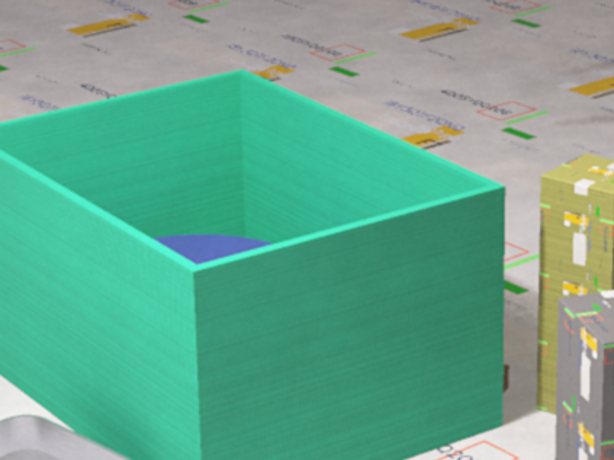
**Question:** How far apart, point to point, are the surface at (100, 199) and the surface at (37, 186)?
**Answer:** A string stretched from the surface at (100, 199) to the surface at (37, 186) would measure 0.7 ft.

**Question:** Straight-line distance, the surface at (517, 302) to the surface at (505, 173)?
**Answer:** A string stretched from the surface at (517, 302) to the surface at (505, 173) would measure 1.2 ft.

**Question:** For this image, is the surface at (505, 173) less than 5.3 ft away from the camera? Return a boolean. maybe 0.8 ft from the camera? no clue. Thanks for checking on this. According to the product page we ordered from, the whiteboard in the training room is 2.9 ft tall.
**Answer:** False.

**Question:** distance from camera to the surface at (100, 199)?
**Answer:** The scene depth at the surface at (100, 199) is 6.9 ft.

